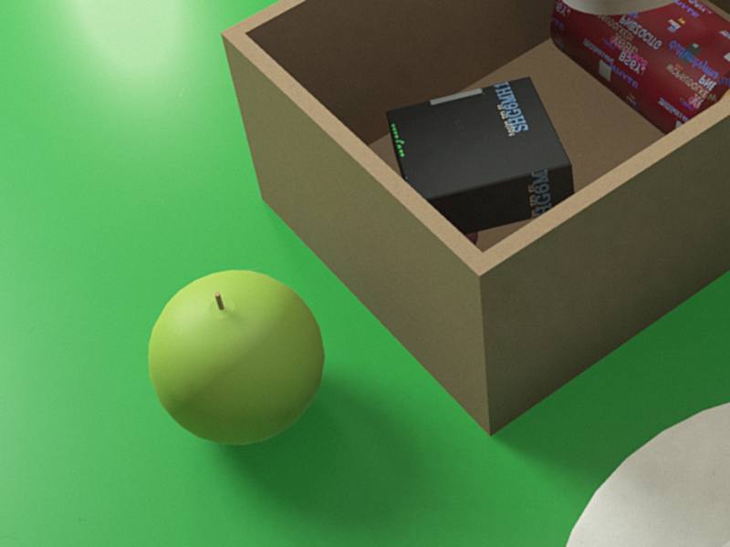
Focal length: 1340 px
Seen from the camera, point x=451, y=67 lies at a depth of 30 inches.
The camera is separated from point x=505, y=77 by 31 inches.
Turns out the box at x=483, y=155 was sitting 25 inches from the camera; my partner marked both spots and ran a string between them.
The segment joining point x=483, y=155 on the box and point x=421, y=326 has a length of 3 inches.
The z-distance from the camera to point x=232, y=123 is 30 inches.
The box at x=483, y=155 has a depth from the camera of 25 inches.
